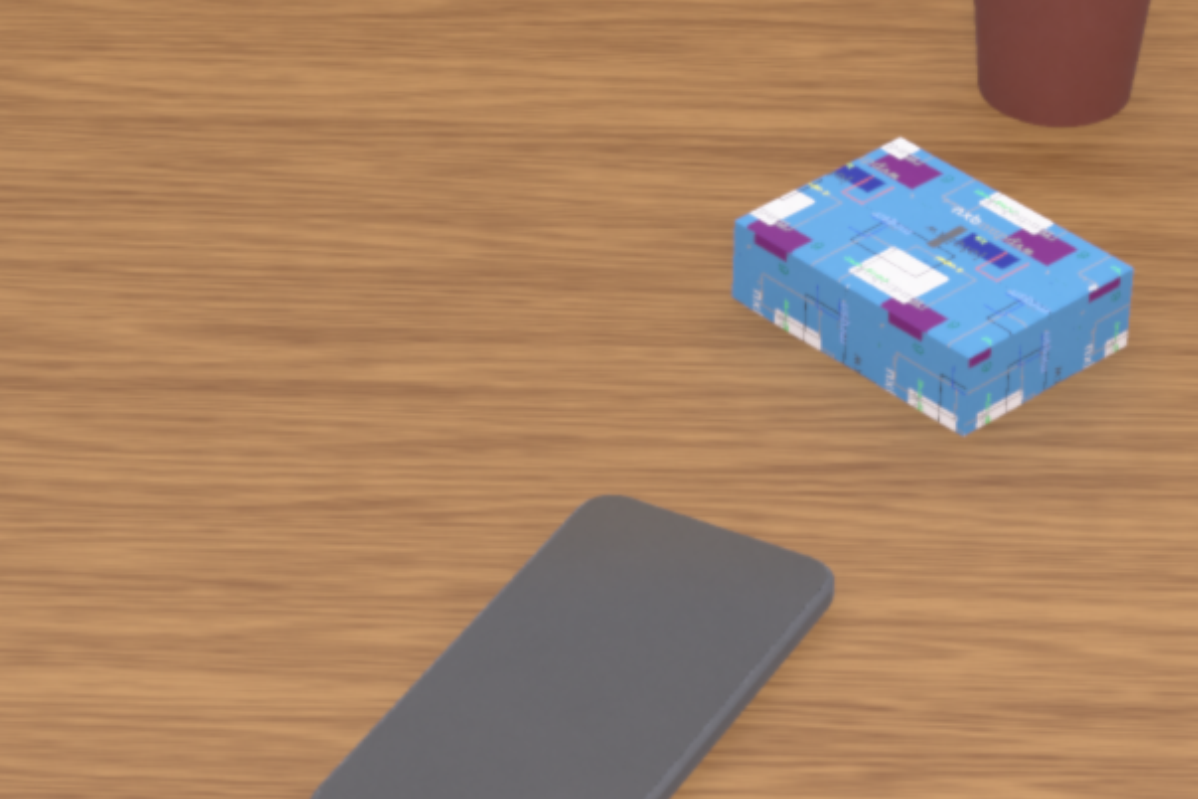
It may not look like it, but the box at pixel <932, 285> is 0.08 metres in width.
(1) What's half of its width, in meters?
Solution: 0.04 metres.
